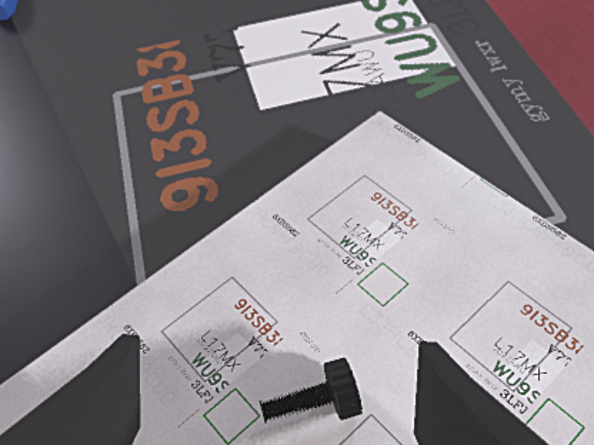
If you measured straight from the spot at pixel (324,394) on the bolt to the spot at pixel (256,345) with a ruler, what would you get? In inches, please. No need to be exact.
Somewhere around 1 inch.
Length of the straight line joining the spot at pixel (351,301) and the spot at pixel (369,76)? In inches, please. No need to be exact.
About 5 inches, straight-line.
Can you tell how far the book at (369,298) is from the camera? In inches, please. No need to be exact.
Approximately 7 inches.
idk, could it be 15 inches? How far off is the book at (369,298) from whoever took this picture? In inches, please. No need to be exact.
Approximately 7 inches.
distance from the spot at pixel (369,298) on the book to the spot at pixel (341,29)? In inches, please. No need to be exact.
~6 inches
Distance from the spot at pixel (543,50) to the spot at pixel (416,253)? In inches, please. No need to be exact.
Looks like 64 inches.
